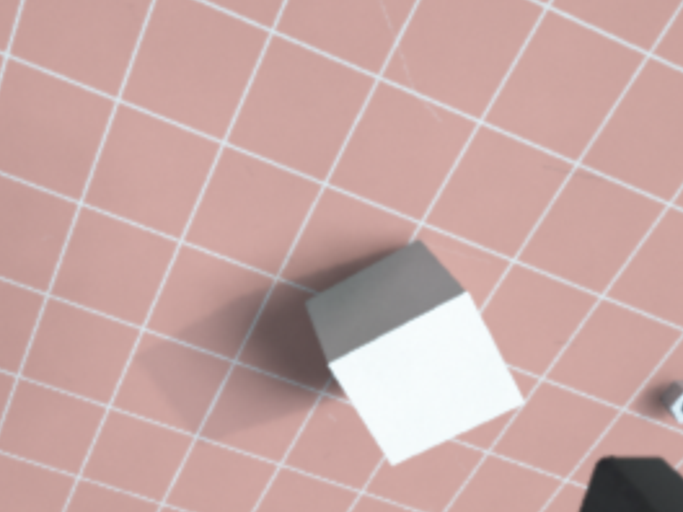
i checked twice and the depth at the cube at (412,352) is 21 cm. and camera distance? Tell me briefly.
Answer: 21 cm from the camera.
